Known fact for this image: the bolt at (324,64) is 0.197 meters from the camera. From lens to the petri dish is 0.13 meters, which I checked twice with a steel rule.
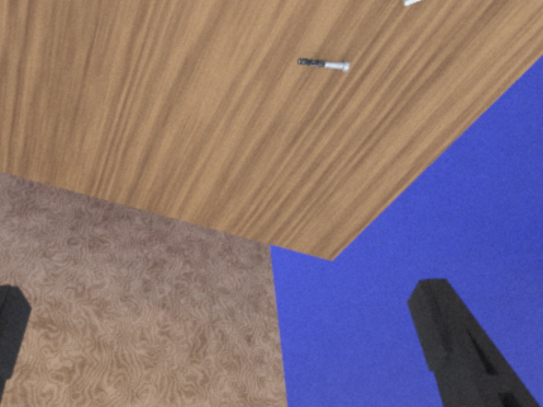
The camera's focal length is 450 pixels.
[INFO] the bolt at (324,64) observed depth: 0.197 meters
